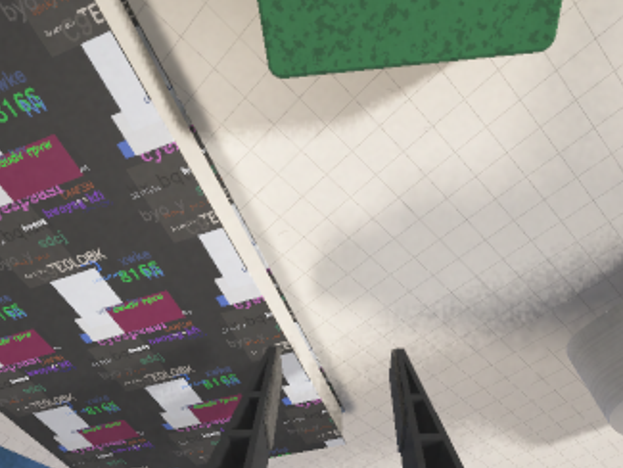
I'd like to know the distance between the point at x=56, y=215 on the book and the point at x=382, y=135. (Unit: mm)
116 mm
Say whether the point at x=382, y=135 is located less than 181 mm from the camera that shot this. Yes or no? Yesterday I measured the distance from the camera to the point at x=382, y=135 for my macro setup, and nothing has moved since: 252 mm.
no
